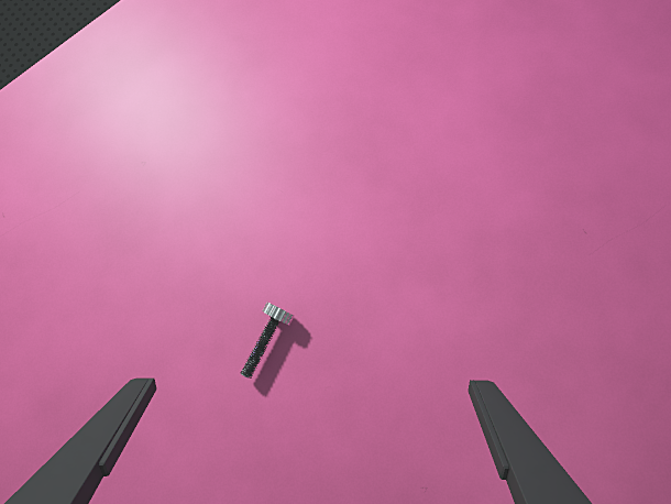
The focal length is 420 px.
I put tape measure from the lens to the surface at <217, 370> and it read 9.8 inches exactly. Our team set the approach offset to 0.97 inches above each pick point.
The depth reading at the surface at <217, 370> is 9.8 inches.
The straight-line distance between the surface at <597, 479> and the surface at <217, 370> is 8.6 inches.
